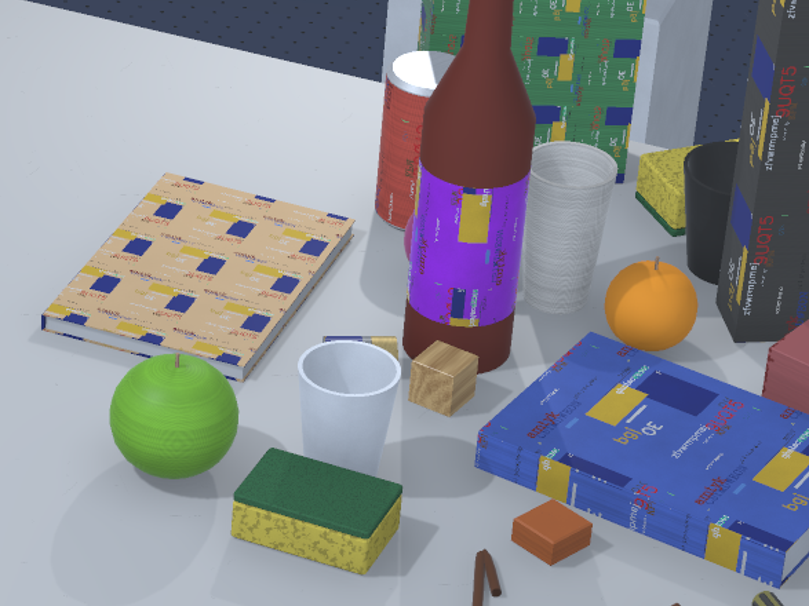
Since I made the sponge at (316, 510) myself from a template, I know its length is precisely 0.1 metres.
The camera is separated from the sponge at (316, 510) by 2.27 metres.
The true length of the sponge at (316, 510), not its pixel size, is 0.1 metres.
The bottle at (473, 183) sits 2.4 metres from the camera.
